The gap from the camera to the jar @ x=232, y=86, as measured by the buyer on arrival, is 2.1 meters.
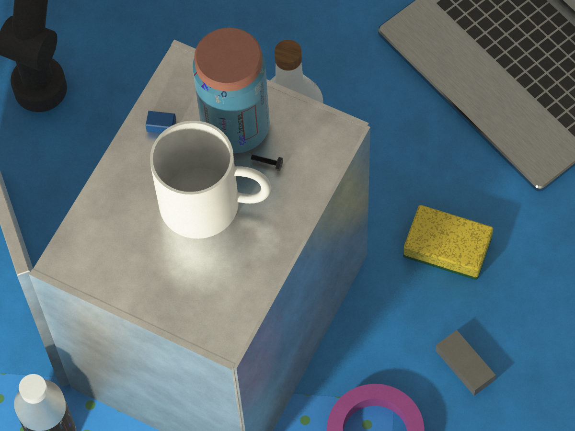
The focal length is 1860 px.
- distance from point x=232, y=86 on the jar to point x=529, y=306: 0.66 meters
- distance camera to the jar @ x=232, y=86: 2.1 meters
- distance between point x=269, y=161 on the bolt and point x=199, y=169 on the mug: 0.09 meters
